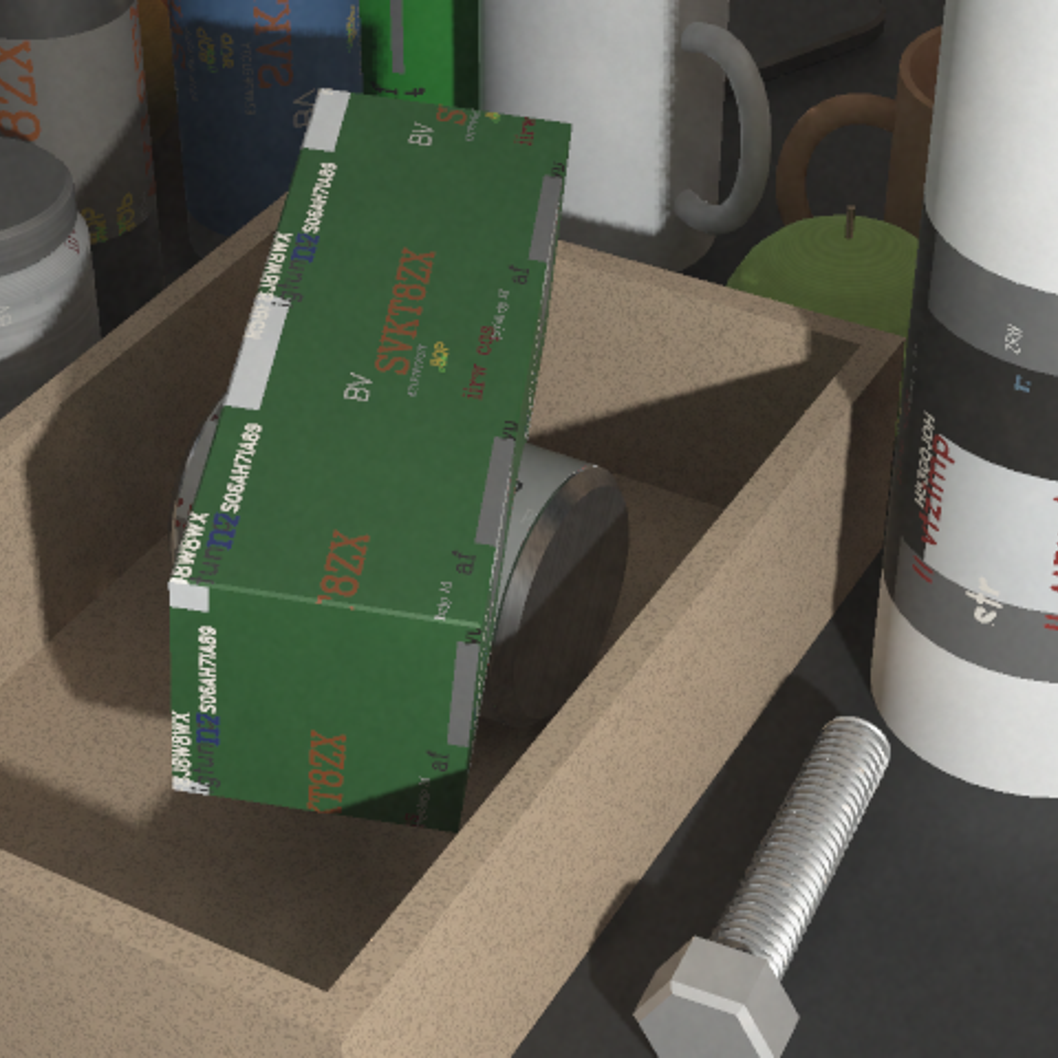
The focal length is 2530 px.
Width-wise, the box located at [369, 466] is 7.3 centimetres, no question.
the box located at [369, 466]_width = 7.3 centimetres.
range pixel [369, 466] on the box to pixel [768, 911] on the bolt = 14.9 centimetres.
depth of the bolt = 62.8 centimetres.
